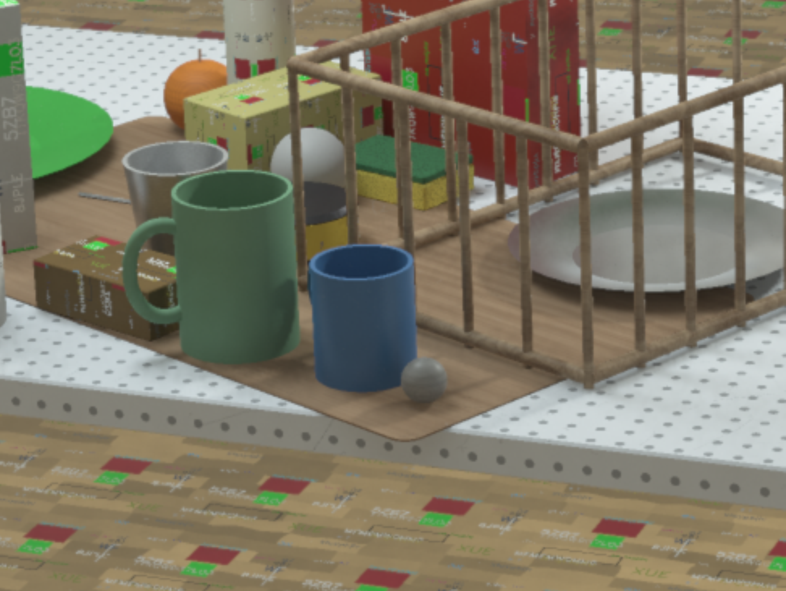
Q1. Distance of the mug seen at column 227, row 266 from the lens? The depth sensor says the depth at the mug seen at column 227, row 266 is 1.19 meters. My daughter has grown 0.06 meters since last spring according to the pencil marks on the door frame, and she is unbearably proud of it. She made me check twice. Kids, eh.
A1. 1.19 meters

